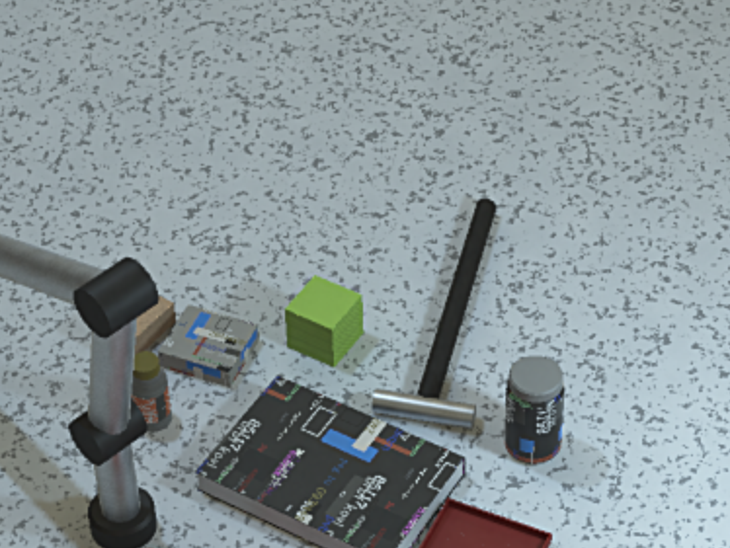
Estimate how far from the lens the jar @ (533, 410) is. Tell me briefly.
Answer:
Depth: 2.29 meters.
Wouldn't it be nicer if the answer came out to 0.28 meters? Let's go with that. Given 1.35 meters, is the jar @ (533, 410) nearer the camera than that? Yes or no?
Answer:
no
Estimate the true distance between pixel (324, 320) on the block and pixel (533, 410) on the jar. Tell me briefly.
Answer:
Estimated: 0.27 meters.
